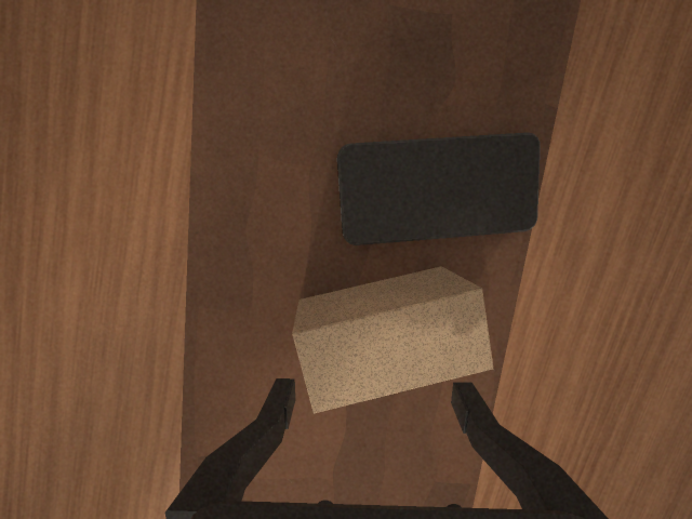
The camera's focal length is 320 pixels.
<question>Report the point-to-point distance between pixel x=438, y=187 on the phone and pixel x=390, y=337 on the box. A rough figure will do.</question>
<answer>12cm</answer>
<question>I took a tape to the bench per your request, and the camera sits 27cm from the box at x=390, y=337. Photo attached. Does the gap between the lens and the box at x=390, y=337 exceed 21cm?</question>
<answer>yes</answer>
